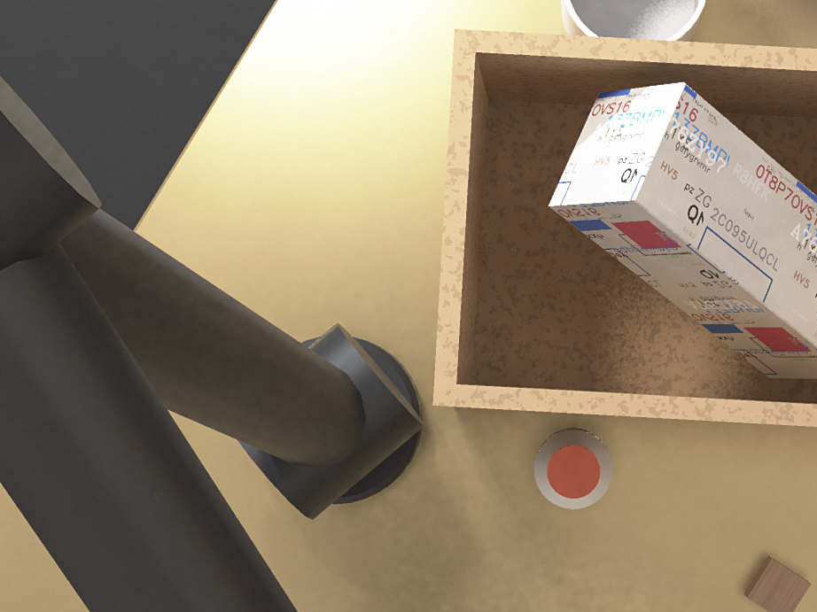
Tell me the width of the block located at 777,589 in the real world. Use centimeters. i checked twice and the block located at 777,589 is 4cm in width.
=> 4
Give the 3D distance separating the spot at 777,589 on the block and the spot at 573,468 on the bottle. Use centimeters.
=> 23
